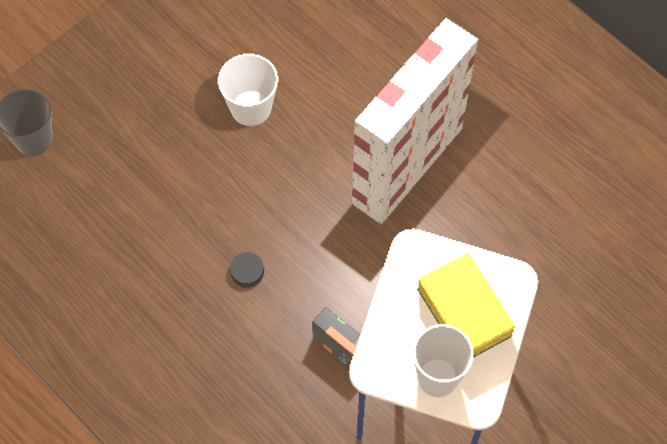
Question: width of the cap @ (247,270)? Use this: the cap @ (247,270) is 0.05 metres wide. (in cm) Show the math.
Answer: Actual size: about 5.0 cm (given)
Answer: 5.0 cm
